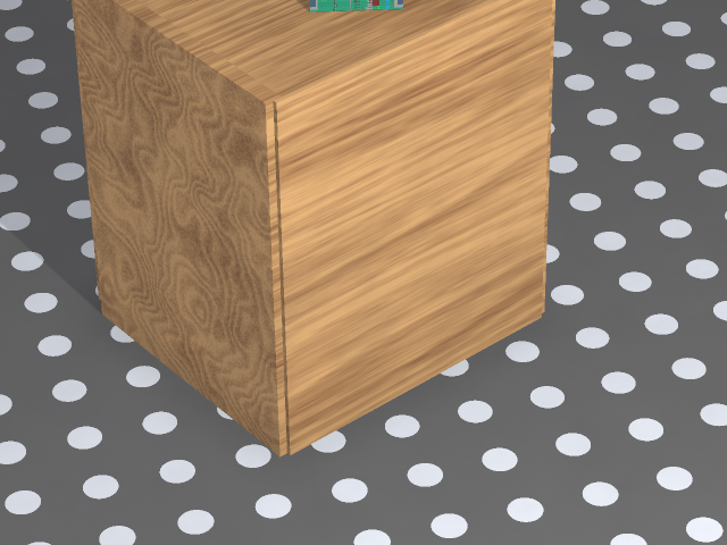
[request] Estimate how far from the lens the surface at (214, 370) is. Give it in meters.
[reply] 1.93 meters from the camera.
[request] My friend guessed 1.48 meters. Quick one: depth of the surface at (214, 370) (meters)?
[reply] That's 1.93 meters.
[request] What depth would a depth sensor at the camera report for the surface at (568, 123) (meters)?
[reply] It's roughly 2.24 meters from the lens.
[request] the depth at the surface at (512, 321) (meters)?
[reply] Depth: 2.01 meters.
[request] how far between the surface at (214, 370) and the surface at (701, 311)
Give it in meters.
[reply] They're about 0.38 meters apart.
